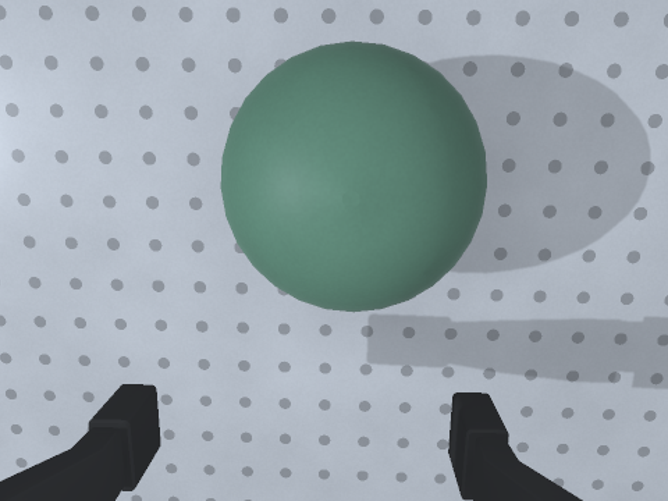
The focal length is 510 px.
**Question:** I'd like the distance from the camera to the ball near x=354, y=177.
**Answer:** Approx. 3.7 in.

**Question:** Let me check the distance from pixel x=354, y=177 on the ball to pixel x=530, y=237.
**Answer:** Approx. 3.5 in.

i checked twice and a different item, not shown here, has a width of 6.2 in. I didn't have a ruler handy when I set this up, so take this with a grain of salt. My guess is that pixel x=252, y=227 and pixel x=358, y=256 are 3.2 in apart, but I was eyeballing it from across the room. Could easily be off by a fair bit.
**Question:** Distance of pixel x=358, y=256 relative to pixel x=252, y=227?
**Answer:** Approx. 0.9 in.

